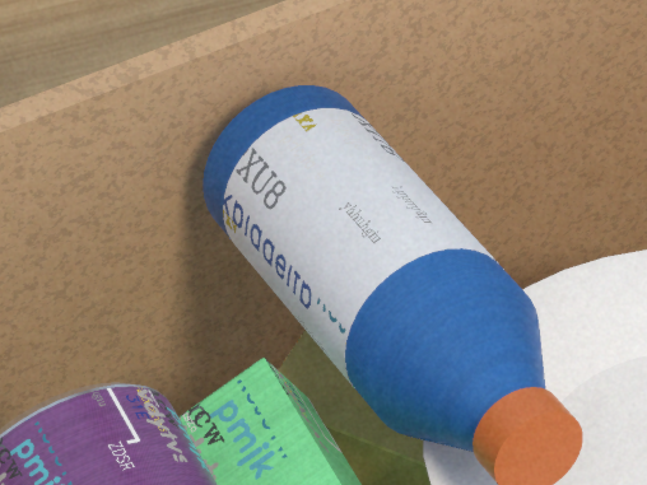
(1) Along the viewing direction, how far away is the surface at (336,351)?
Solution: Roughly 1138 millimetres from the viewpoint.
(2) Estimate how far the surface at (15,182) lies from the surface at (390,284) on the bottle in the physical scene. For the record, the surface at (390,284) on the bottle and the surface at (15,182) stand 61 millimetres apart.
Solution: It comes to 61 millimetres.
